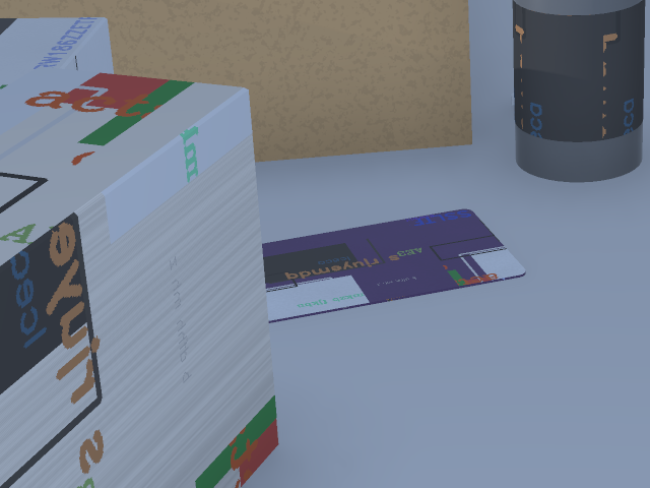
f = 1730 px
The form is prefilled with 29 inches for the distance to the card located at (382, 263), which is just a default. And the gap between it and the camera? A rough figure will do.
Depth: 22 inches.
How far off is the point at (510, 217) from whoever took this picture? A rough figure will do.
I'd say 23 inches.
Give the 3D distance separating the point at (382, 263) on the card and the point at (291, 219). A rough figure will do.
They're about 2 inches apart.
